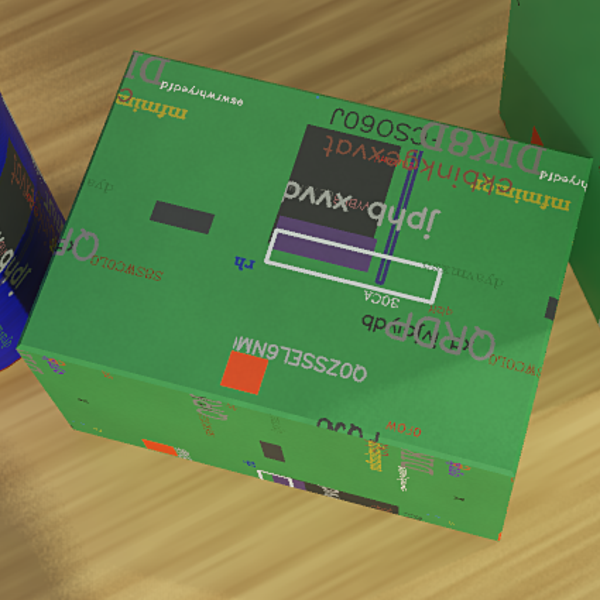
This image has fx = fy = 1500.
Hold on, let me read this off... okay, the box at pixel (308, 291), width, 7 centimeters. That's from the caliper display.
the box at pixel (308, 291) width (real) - 7 centimeters
